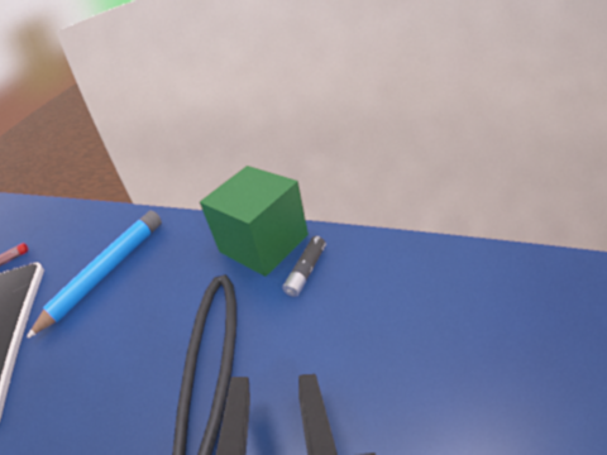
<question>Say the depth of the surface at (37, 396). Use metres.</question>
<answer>It's roughly 0.188 m from the lens.</answer>
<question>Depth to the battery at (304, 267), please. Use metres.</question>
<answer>I'd estimate 0.233 m.</answer>
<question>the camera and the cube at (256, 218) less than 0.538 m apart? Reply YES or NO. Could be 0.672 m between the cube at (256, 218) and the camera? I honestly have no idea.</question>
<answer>YES</answer>
